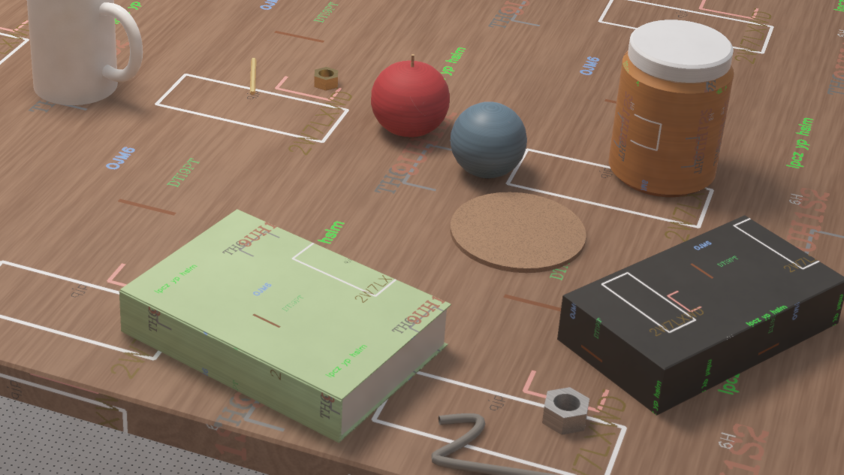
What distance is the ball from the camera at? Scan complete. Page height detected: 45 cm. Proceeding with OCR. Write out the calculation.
Real span ≈ 5.5 cm
Edges: (450, 139), (526, 139)
Apparent span = 526 − 450 = 76 px
Focal length ≈ 1660 px
Distance from the camera = focal length × real span ÷ apparent span = 1660 × 5.5 ÷ 76 = 120.1 cm
